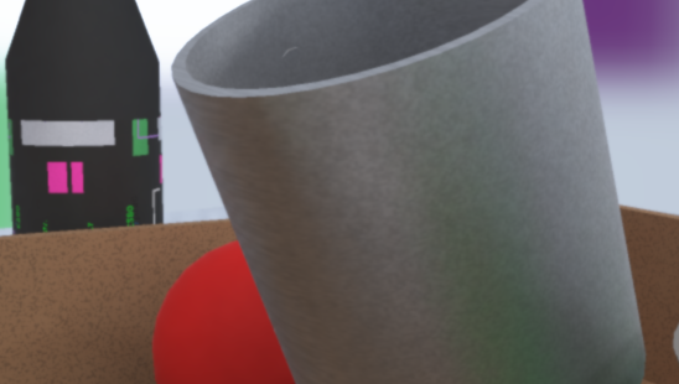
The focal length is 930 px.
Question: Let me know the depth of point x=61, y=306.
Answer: 13.5 inches.

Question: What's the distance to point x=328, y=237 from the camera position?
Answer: 6.6 inches.

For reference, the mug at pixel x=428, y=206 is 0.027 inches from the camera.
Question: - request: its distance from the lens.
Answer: I think there's been a mix-up: it looks like 6.3 inches, not 0.027 inches.

